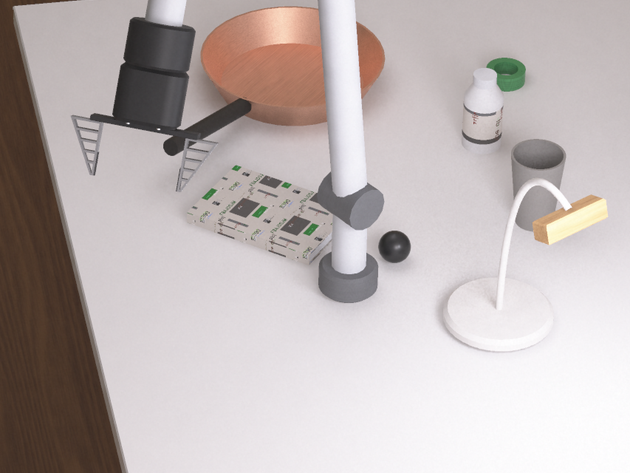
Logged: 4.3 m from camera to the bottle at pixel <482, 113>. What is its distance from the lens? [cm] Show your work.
Distance from the camera = 430.0 cm (from the question)
So the depth is 430.0 cm.
